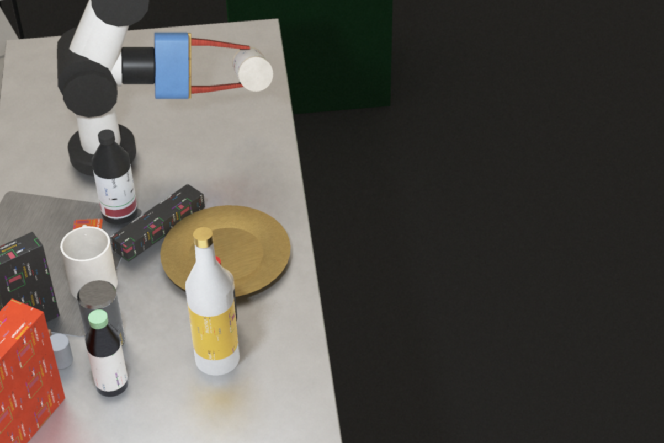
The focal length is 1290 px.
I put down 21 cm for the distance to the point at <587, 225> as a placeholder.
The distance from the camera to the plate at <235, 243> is 242 cm.
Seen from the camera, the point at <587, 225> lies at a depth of 368 cm.
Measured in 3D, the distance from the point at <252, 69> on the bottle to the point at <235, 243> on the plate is 33 cm.
